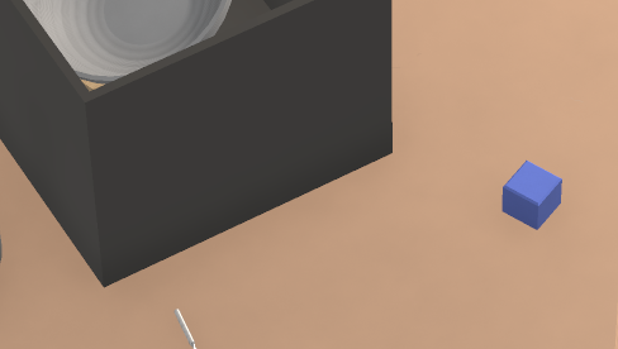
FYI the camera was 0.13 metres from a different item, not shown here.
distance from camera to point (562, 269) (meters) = 2.2
